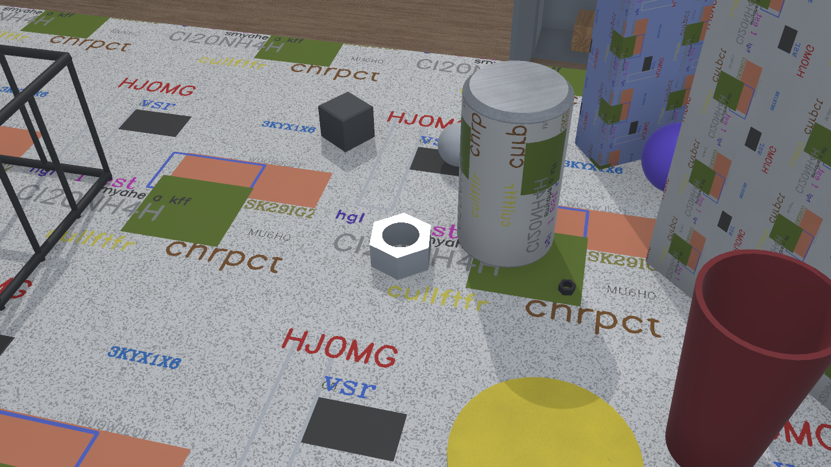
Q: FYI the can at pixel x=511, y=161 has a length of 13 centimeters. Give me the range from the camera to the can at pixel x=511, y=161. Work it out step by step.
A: Real size = 13.0 cm (your figure)
Endpoints: (492, 264), (523, 61)
Size in pixels = √((523 − 492)² + (264 − 61)²) = 205 px
Focal length ≈ 780 px
Depth = focal length × real size ÷ size in pixels = 780 × 13.0 ÷ 205 = 49.5 cm
